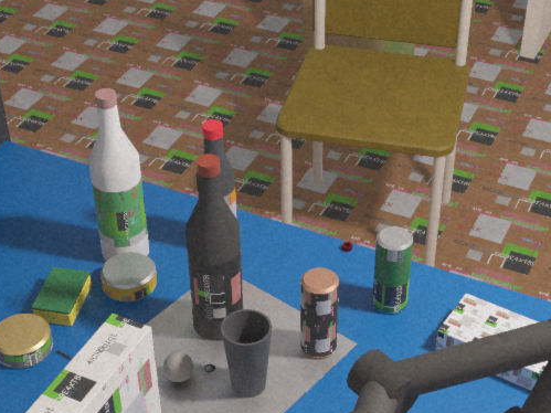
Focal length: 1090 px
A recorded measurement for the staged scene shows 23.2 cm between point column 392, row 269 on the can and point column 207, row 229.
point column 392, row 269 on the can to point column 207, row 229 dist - 23.2 cm
